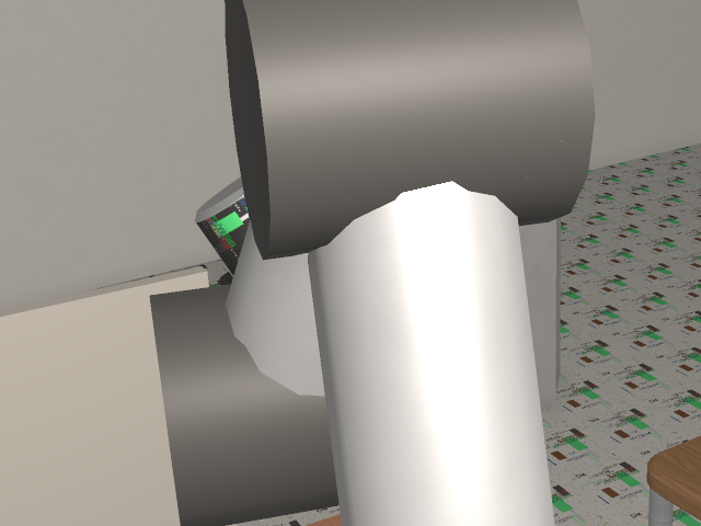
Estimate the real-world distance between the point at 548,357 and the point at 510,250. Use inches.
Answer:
79.7 in or so.
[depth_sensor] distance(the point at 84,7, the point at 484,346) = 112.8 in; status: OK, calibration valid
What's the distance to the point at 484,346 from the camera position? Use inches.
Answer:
13.3 in.
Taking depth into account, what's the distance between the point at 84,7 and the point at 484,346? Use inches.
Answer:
According to the information above, 112.8 in.
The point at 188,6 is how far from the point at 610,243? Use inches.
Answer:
Straight line: 57.2 in.
